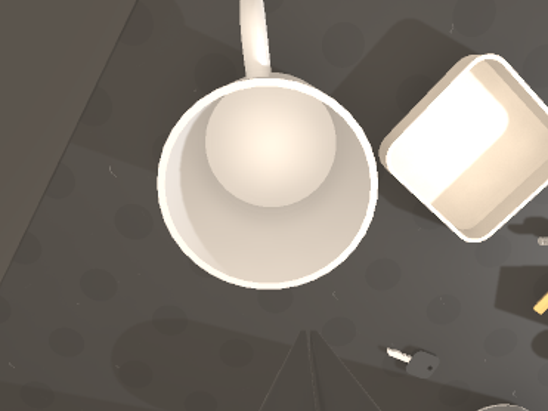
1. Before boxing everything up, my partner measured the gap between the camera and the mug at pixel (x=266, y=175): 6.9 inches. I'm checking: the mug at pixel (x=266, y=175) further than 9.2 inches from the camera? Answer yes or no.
No.
